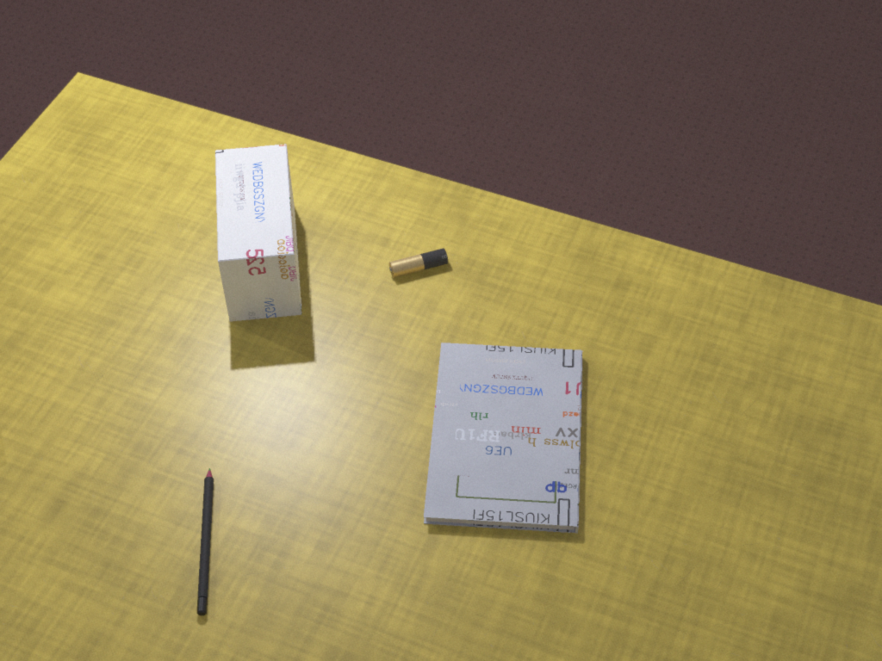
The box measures 6.4 centimetres across.
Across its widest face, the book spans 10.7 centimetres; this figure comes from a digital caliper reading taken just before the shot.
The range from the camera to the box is 110.9 centimetres.
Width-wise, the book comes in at 10.7 centimetres.
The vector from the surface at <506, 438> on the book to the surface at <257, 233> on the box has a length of 24.4 centimetres.
